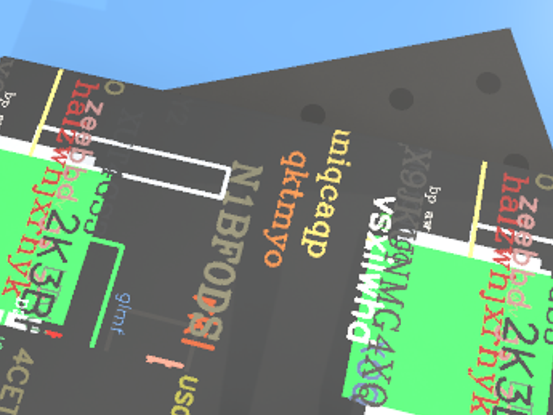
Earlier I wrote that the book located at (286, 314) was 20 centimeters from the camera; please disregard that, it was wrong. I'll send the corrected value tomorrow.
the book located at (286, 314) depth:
14 centimeters
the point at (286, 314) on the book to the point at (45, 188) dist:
7 centimeters
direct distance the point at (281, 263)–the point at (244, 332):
2 centimeters
